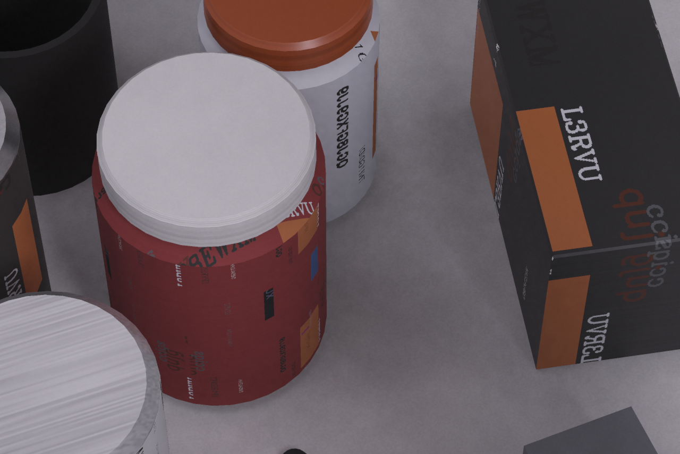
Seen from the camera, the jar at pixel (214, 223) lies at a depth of 722 millimetres.
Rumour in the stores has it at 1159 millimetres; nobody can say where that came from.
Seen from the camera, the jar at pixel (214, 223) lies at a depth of 722 millimetres.
